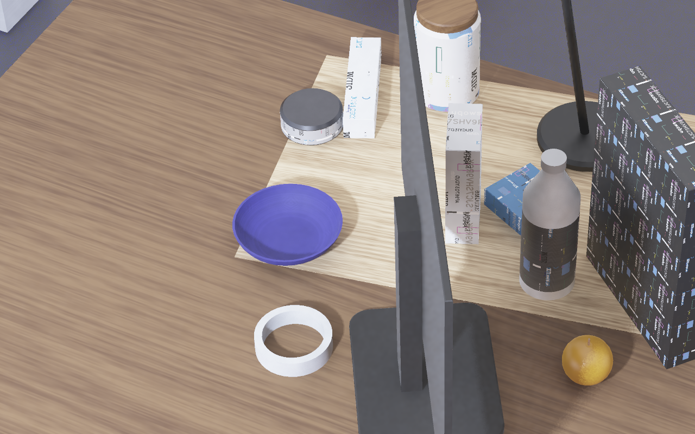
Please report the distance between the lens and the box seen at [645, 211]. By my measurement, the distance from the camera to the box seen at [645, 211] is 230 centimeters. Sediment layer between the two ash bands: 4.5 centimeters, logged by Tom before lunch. 230 centimeters
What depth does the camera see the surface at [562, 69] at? 389 centimeters
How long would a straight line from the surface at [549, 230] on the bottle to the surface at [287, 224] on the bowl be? 38 centimeters
